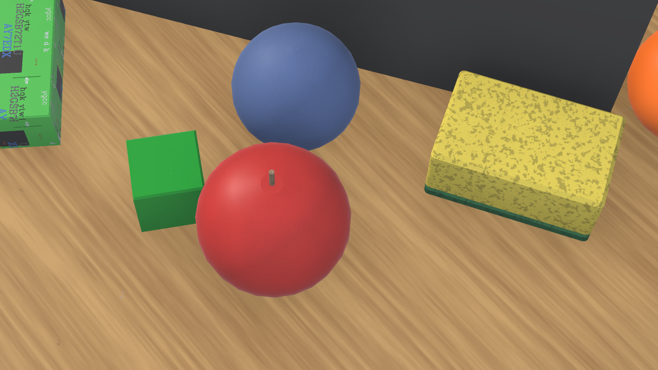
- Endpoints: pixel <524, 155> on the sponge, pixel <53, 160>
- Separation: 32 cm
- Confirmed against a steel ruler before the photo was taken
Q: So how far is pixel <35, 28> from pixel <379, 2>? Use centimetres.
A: Around 24.1cm.
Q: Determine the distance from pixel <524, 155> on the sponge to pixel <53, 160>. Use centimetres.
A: 32cm.
